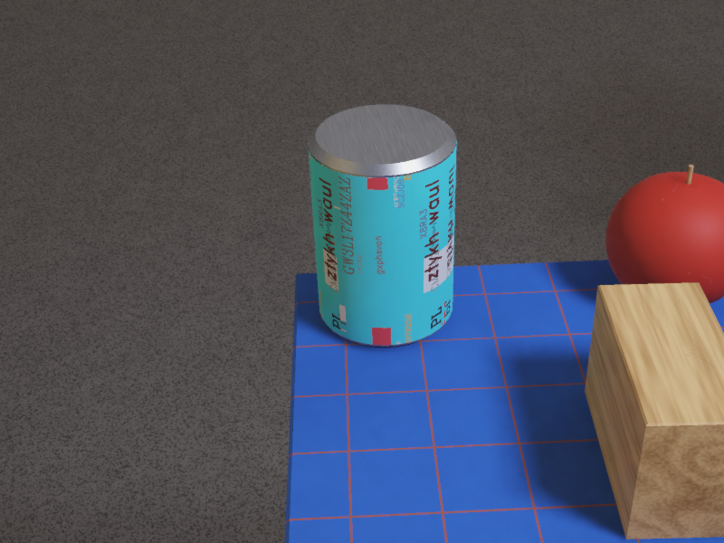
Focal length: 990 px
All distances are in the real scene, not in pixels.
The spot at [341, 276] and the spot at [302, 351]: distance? Approximately 50 mm.
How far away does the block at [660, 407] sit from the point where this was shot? Approximately 385 mm.
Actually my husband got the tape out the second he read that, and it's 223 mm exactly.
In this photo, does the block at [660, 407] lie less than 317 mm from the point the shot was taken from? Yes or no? Yes.
